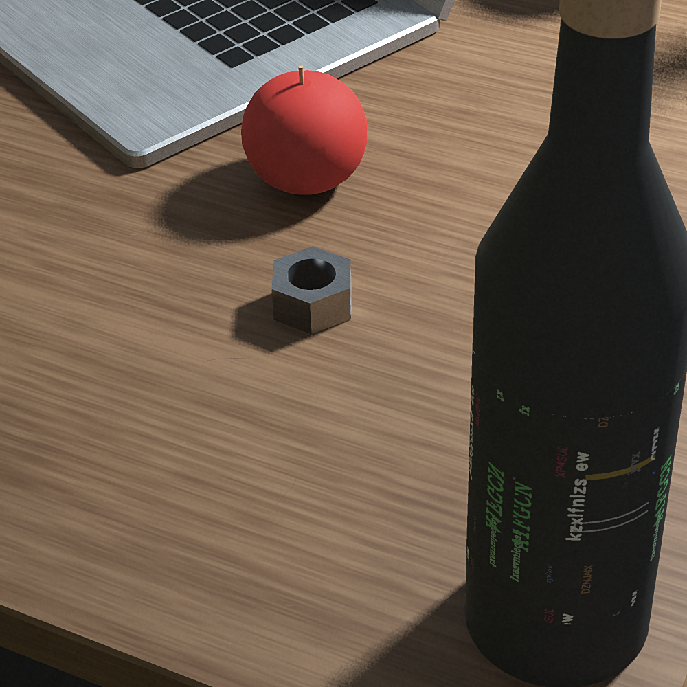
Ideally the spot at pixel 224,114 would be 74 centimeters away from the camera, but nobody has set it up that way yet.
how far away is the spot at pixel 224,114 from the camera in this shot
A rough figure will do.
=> 95 centimeters
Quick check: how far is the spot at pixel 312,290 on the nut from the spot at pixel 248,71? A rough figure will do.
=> 21 centimeters
